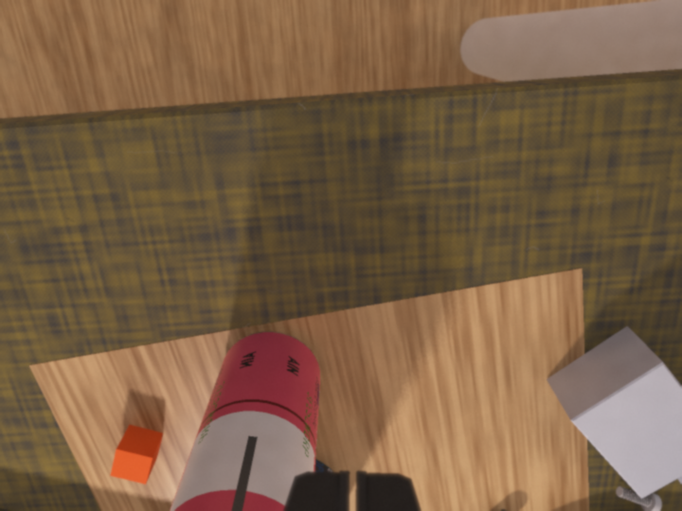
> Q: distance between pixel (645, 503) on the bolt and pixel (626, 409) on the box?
105 mm
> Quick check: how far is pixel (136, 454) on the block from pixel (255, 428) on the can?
118 mm
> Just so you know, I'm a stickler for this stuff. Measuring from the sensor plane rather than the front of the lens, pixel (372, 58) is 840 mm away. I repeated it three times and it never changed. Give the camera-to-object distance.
840 mm
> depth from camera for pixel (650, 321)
260 mm
